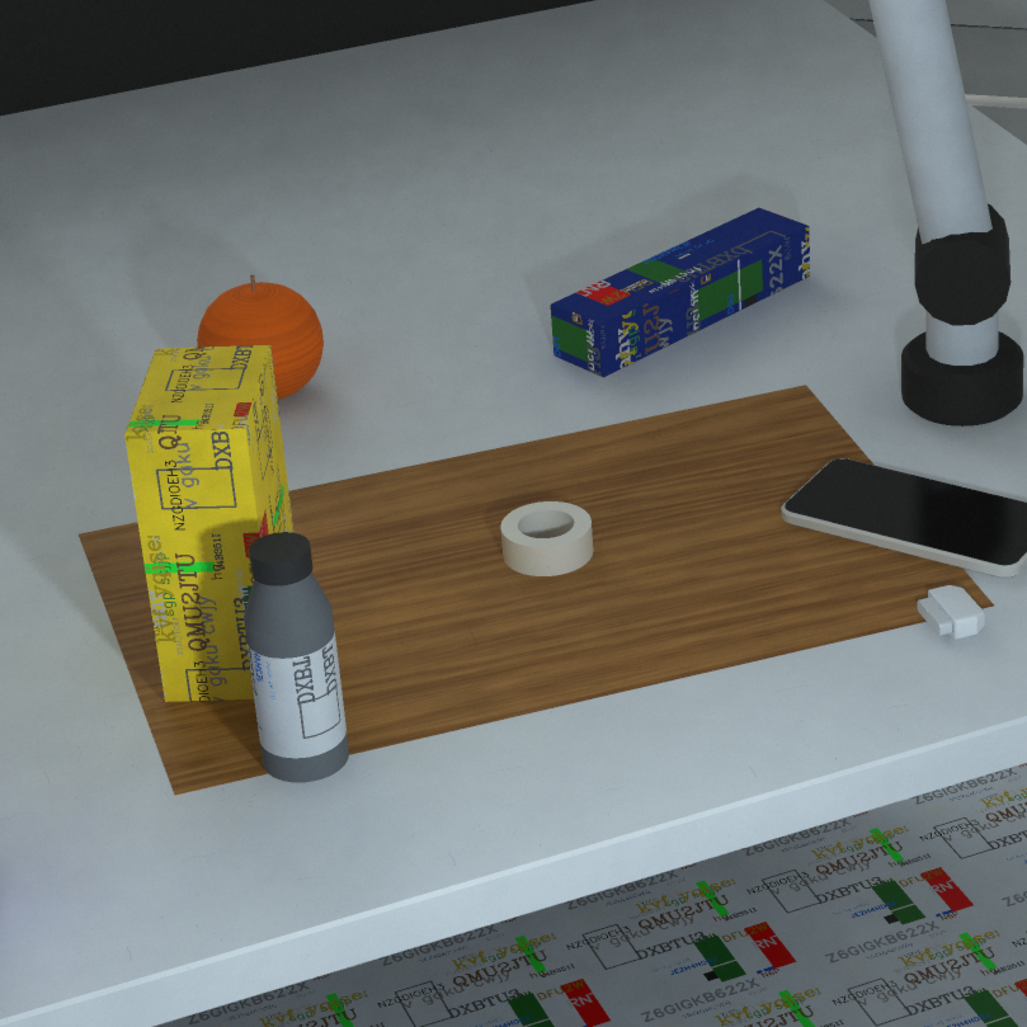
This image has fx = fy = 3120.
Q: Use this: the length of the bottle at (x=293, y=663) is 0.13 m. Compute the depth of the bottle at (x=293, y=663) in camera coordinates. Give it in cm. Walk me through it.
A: Physical size ≈ 13.0 cm (from the question)
Edges: (277, 533), (308, 780)
Apparent size = √((308 - 277)² + (780 - 533)²) = 249 px
Distance = focal length × physical size / apparent size = 3120 × 13.0 / 249 = 162.9 cm
